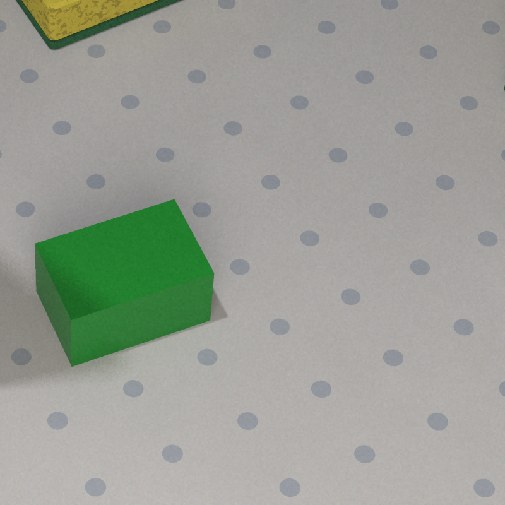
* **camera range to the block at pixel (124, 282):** 904 millimeters
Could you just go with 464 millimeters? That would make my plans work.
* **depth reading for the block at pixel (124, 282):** 904 millimeters
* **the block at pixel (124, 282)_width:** 78 millimeters
